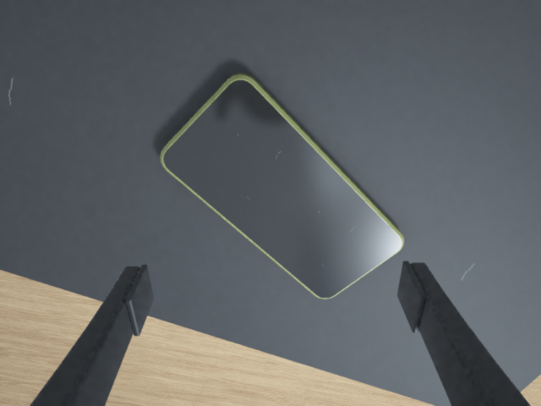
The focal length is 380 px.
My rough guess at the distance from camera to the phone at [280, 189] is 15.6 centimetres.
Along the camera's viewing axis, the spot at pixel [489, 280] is 25.3 centimetres out.
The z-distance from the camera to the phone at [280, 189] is 21.4 centimetres.
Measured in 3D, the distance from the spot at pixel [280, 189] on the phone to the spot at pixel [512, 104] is 12.9 centimetres.
